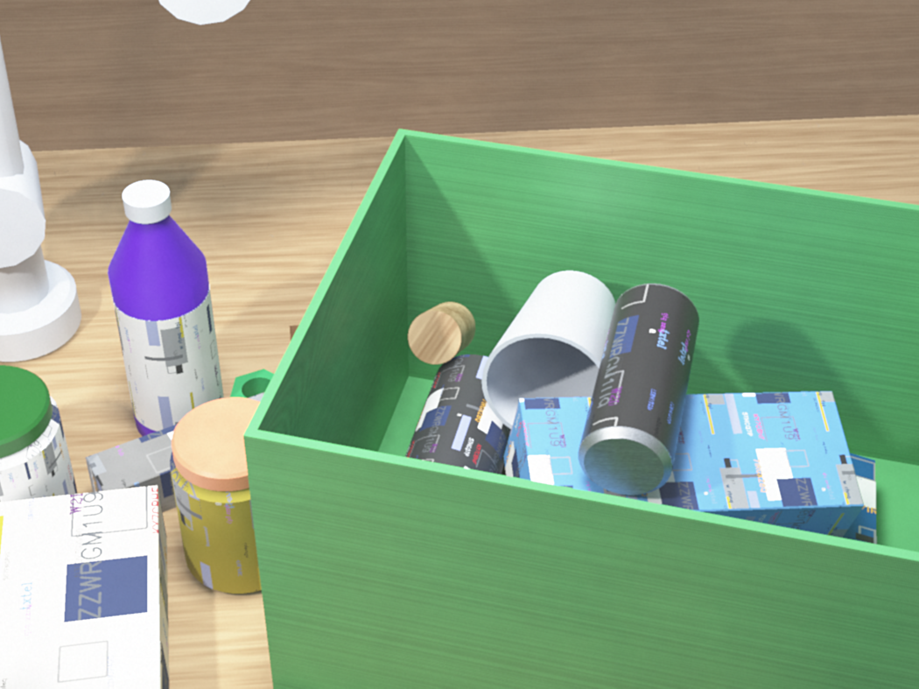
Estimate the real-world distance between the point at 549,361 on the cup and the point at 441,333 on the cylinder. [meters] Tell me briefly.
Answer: approx 0.079 metres
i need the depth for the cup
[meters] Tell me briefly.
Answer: Roughly 0.997 metres.
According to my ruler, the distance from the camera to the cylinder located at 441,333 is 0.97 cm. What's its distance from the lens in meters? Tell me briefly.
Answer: I think there's been a mix-up: it looks like 0.969 metres, not 0.97 cm.
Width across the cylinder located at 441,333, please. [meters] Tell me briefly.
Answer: Looks like 0.034 metres.
